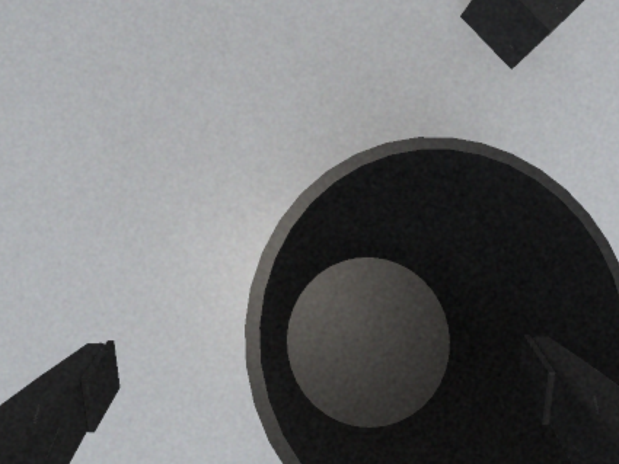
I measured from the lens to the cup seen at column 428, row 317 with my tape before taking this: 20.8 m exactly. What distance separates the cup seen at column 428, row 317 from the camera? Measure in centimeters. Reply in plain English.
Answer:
It looks closer to 20.8 cm, so I'd double-check that 20.8 m.
